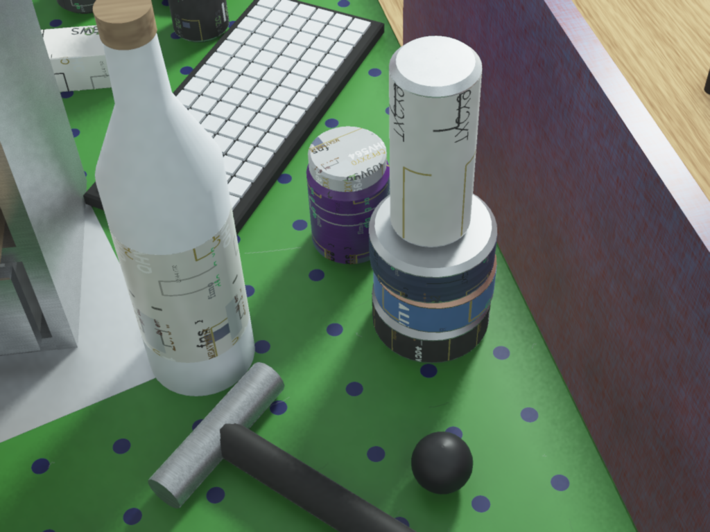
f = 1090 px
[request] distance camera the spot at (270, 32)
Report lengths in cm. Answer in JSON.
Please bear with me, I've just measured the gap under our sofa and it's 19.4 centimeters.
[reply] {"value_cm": 100.1}
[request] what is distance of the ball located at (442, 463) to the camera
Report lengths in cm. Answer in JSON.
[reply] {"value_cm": 67.9}
